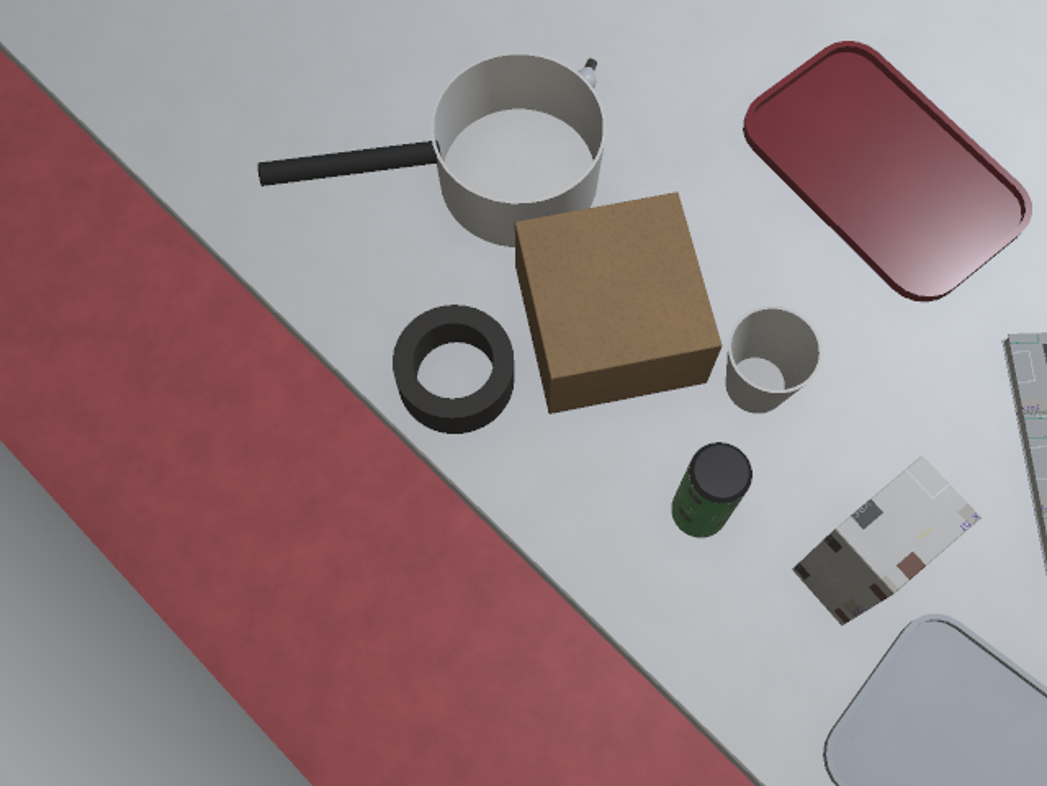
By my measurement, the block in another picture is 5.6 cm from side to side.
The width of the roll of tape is 11.2 cm.
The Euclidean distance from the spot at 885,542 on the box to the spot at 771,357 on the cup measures 26.7 cm.
